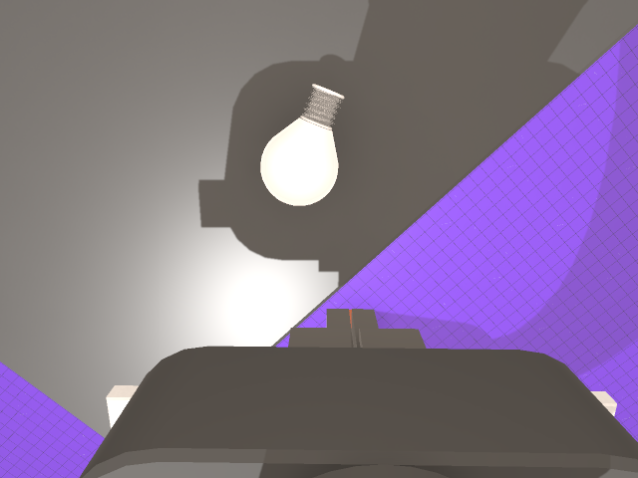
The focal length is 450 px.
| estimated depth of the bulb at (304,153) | 14.7 cm |
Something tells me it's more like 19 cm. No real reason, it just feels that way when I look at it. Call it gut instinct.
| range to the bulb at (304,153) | 14.7 cm |
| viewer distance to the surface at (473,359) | 10.3 cm |
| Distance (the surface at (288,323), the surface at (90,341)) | 8.6 cm |
